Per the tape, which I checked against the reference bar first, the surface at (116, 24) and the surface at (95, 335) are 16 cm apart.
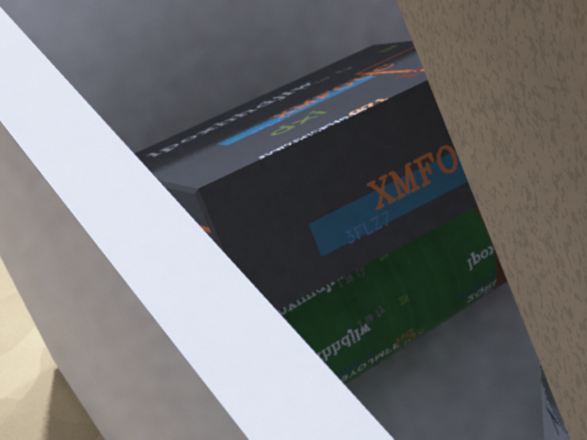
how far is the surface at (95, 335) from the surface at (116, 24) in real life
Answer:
16 cm
